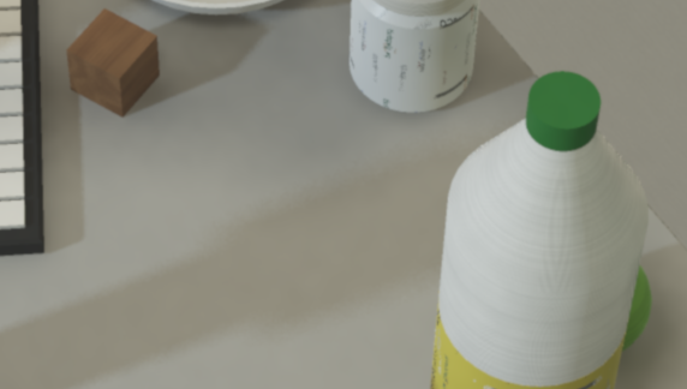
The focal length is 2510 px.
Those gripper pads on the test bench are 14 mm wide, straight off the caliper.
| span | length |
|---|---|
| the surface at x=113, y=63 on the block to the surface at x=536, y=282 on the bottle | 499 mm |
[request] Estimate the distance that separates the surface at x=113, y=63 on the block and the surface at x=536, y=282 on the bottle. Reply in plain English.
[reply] Straight line: 499 mm.
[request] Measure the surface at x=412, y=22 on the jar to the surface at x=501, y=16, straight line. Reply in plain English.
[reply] I get 1478 mm.
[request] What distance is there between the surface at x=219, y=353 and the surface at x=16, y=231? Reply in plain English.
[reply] I get 164 mm.
